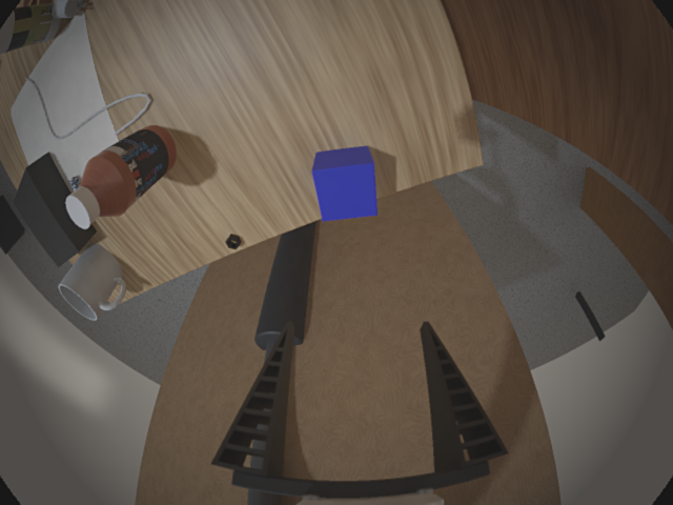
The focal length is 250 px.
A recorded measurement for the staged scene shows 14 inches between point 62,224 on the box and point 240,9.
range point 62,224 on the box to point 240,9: 14 inches.
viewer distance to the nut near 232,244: 11 inches.
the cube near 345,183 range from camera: 7 inches.
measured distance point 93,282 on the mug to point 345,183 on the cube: 16 inches.
